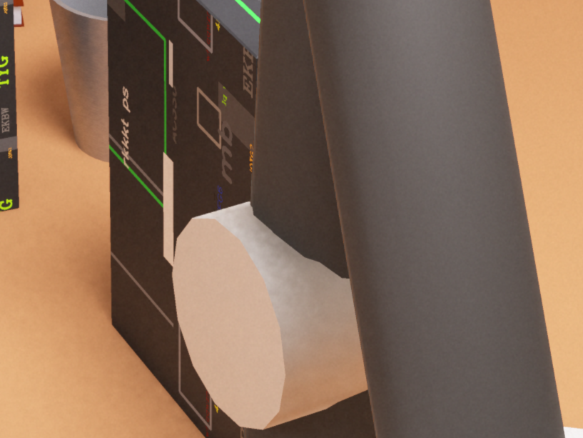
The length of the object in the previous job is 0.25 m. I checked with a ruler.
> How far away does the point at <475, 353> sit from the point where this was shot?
about 1.23 m
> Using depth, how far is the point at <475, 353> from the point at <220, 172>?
about 0.29 m
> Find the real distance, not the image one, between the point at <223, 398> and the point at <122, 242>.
about 0.23 m
